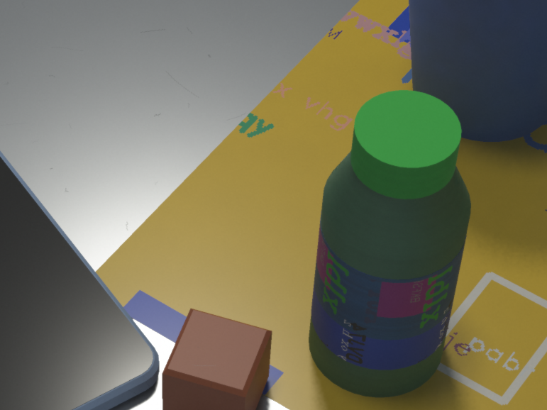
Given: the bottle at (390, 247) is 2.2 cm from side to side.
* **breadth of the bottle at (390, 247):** 2.2 cm.
